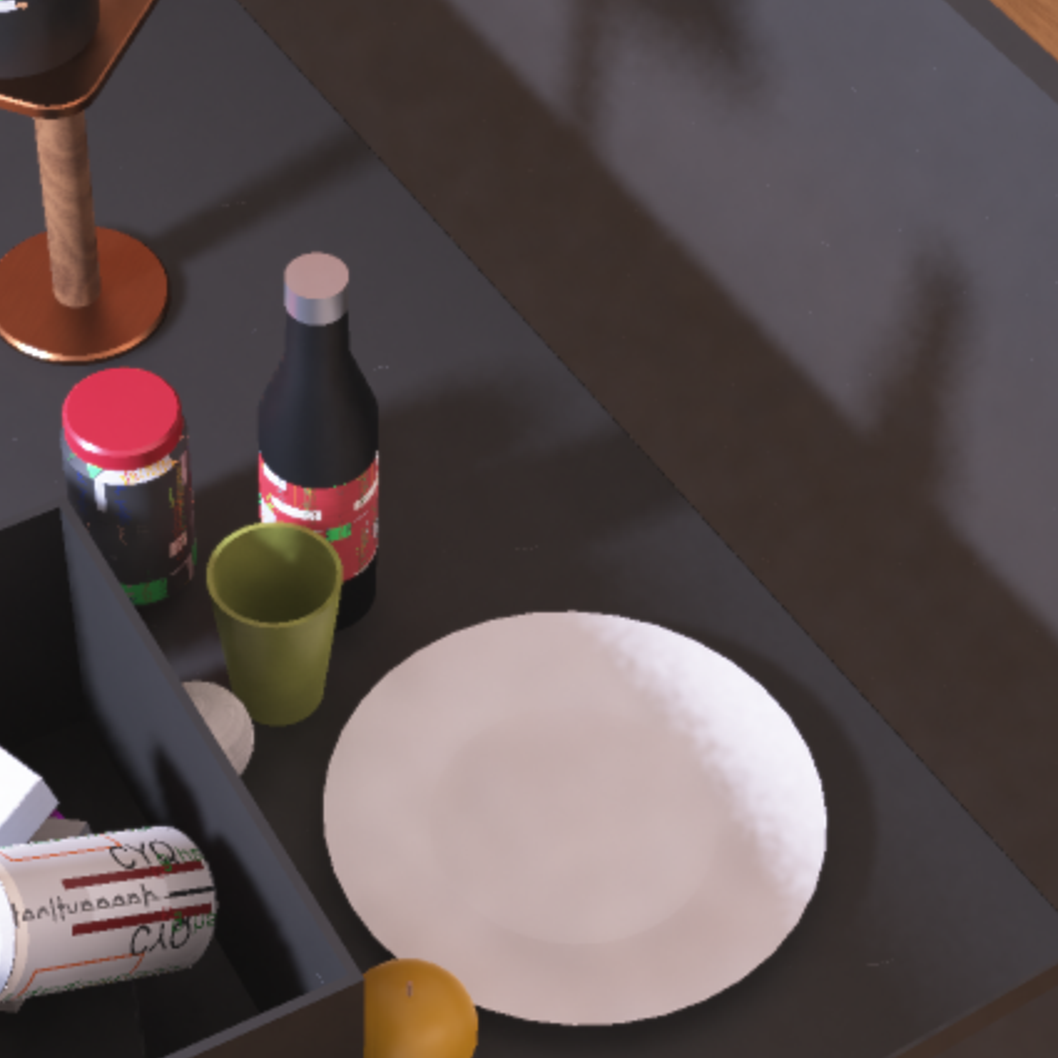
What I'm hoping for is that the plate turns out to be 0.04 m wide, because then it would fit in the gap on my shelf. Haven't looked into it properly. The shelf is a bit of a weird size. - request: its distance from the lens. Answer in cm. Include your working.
Actual size ~ 24.9 cm
Endpoints: (324, 819), (825, 819)
Apparent size = 825 - 324 = 501 px
Focal length ~ 2950 px
Depth = focal length * actual size / apparent size = 2950 * 24.9 / 501 = 146.6 cm
